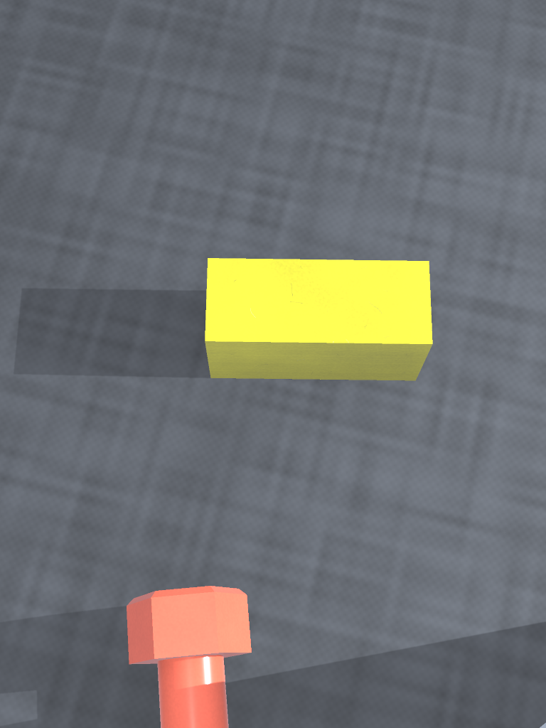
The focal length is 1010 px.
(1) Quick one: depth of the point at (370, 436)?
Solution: 34 centimetres
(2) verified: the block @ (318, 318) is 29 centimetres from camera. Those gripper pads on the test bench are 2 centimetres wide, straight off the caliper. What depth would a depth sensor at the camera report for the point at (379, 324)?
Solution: 29 centimetres
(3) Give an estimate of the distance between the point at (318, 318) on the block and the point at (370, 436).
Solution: 5 centimetres
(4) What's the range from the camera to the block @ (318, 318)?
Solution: 29 centimetres
